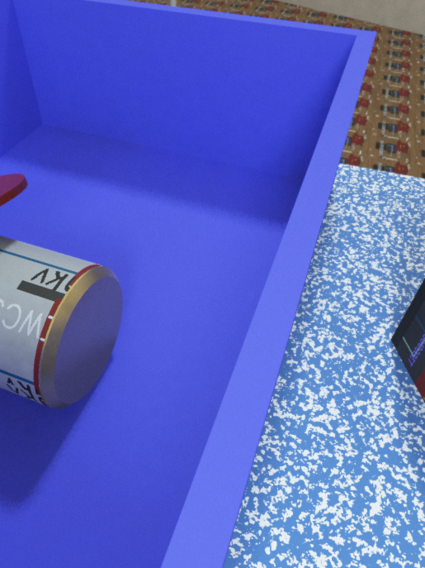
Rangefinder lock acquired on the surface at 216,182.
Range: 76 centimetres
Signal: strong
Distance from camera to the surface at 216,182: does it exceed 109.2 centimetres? no
